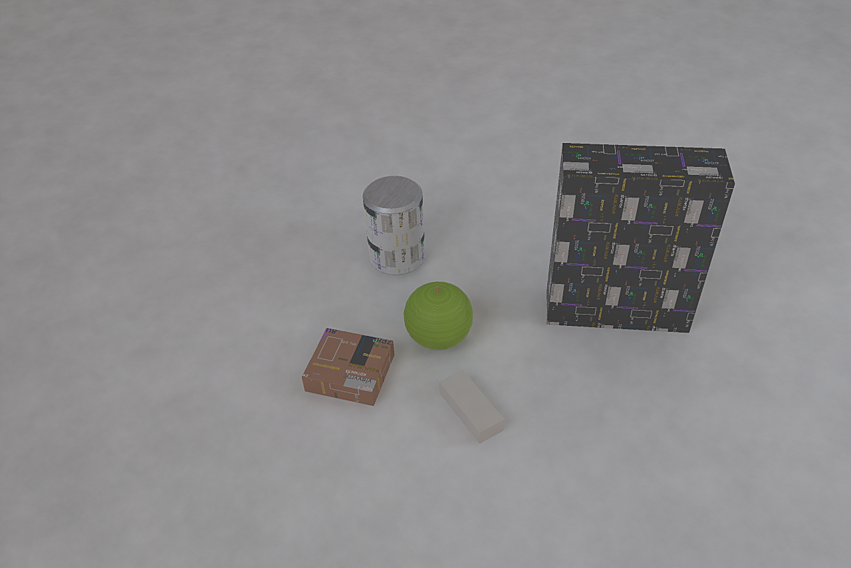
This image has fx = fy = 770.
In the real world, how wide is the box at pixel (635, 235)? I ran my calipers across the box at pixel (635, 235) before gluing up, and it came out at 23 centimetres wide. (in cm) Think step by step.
Actual size = 23.0 cm, as given
No estimate is needed, so the answer is 23.0 cm.
